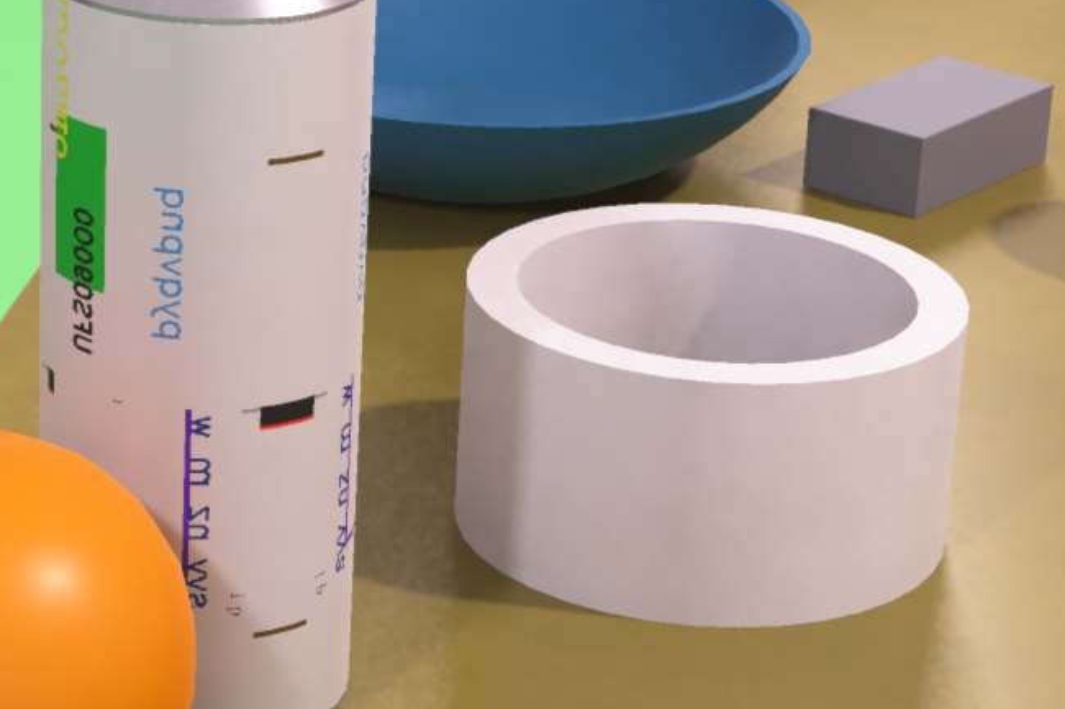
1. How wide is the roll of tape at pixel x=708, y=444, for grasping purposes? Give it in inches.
3.6
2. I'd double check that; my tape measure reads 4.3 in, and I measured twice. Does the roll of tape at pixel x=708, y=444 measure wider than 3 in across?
yep
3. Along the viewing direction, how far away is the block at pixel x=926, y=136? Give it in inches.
42.8
